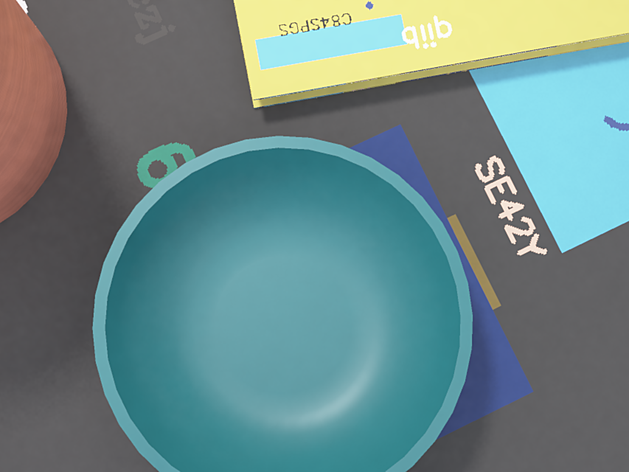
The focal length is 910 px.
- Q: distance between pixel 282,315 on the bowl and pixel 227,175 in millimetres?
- The direct distance between pixel 282,315 on the bowl and pixel 227,175 works out to 41 mm.
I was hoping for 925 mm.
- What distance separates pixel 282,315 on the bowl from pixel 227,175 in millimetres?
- The 3D distance between pixel 282,315 on the bowl and pixel 227,175 comes to 41 mm.
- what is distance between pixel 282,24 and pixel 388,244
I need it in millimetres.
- The vector from pixel 282,24 to pixel 388,244 has a length of 67 mm.
